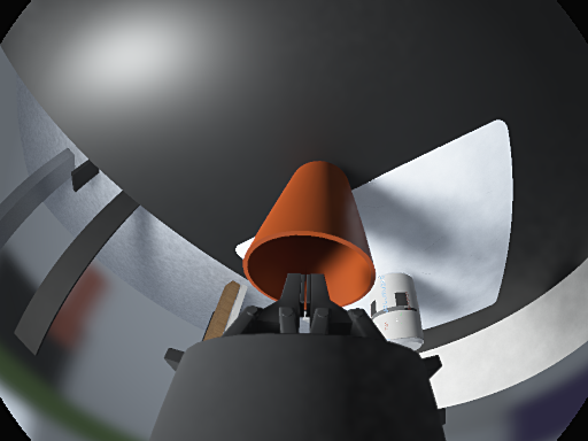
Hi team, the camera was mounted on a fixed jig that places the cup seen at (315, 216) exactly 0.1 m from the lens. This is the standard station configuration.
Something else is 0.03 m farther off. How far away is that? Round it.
0.13 m

